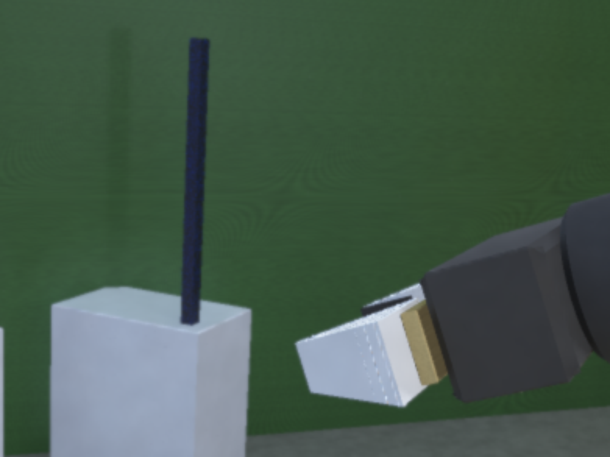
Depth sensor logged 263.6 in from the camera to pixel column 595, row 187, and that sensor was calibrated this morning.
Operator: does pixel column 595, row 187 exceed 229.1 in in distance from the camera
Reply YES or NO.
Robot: YES
